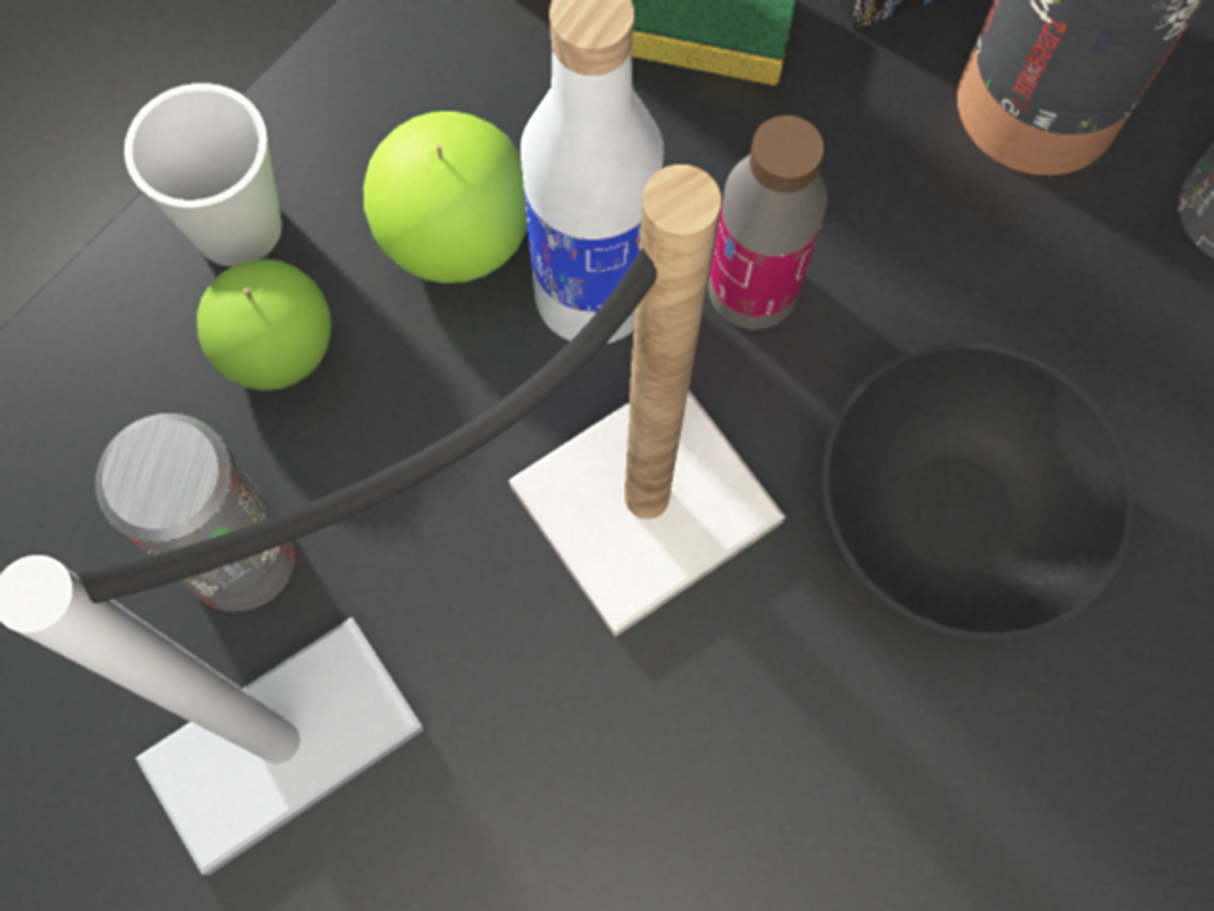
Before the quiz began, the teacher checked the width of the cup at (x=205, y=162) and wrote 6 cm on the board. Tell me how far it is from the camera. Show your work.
Physical span = 6.0 cm (given)
Endpoints: (168, 215), (262, 126)
Span in pixels = sqrt((262 - 168)**2 + (215 - 126)**2) = 129 px
Focal length ~ 1400 px
Depth = focal length * physical span / span in pixels = 1400 * 6.0 / 129 = 65.1 cm
